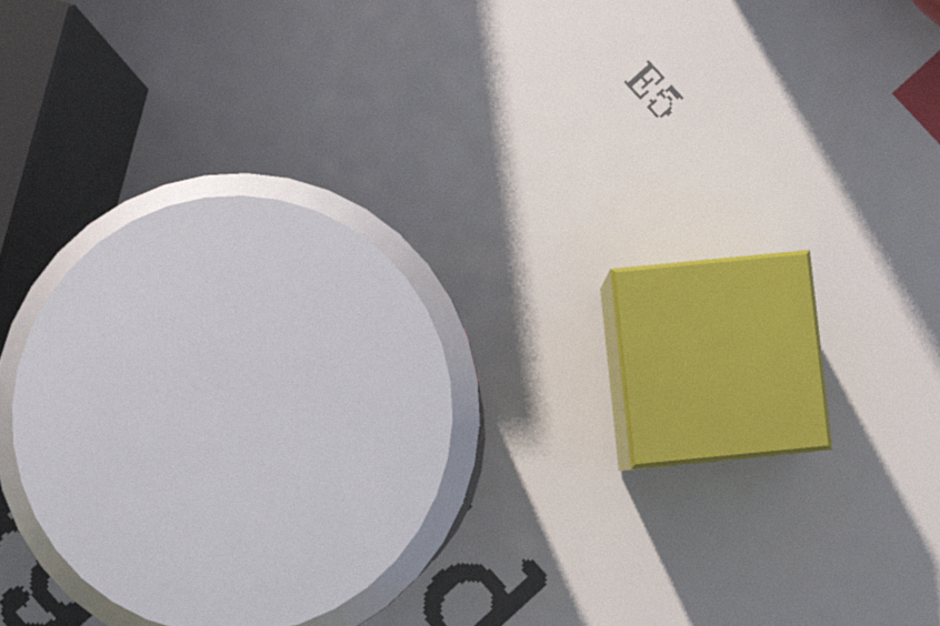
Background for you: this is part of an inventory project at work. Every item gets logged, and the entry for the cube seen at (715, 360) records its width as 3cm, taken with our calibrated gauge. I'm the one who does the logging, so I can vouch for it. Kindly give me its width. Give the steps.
True size ≈ 3.0 cm (as stated)
Answer: 3.0 cm
